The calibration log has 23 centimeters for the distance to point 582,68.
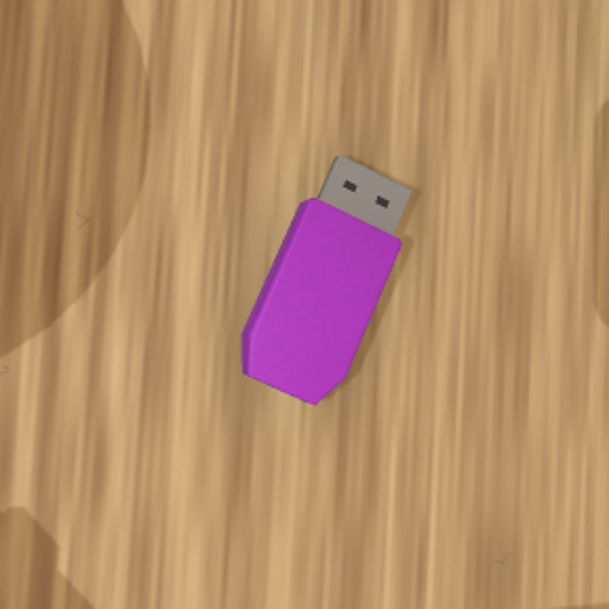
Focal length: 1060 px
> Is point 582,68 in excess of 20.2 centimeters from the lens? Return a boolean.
True
